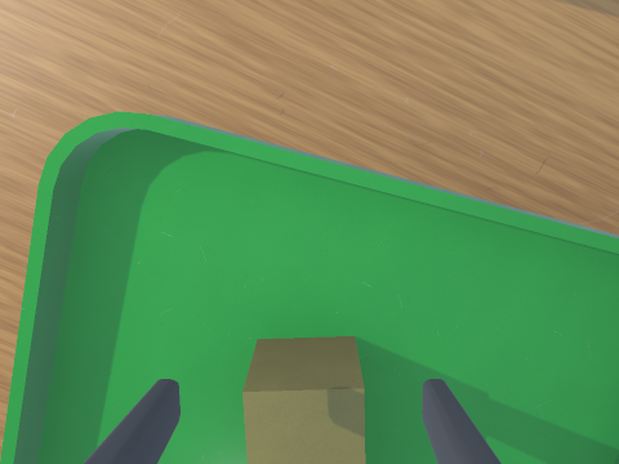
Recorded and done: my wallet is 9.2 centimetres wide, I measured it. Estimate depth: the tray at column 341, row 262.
18.3 centimetres.
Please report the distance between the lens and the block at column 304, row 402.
15.2 centimetres.
